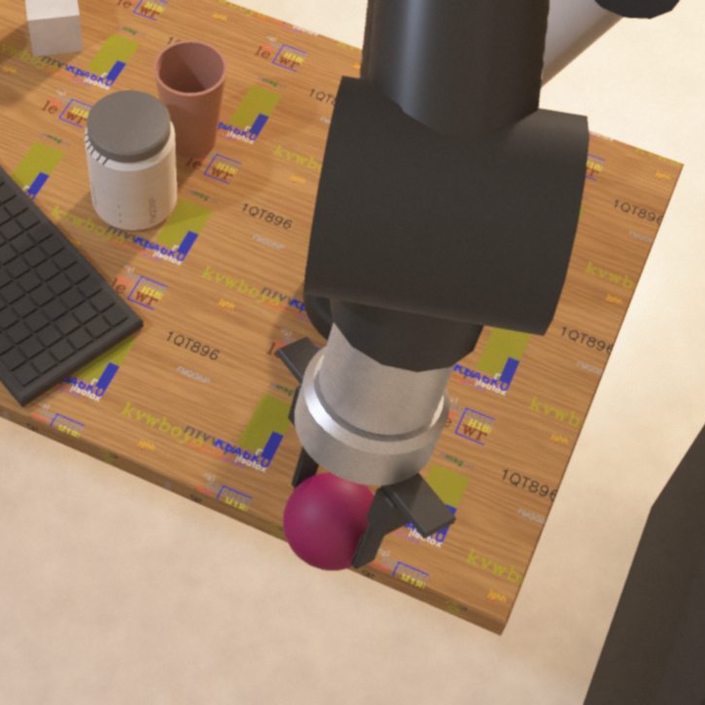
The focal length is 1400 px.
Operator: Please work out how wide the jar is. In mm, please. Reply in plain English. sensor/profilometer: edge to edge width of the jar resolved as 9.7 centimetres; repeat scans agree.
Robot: 97 millimeters wide.
